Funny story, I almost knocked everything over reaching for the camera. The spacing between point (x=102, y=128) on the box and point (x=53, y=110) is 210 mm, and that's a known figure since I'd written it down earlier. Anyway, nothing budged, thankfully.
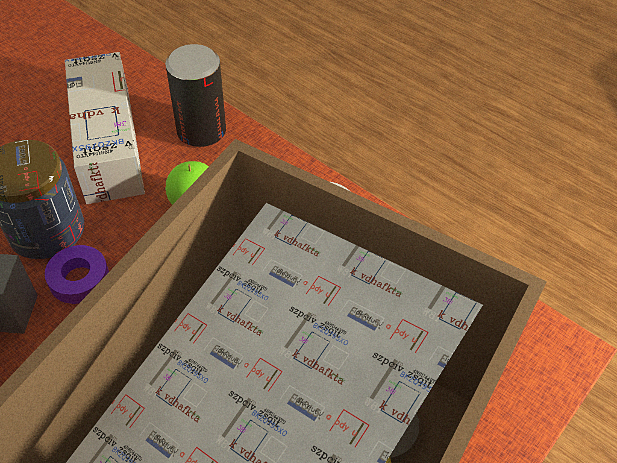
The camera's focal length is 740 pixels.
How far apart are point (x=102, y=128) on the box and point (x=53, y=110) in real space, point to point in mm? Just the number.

210

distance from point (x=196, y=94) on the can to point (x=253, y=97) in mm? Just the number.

1678

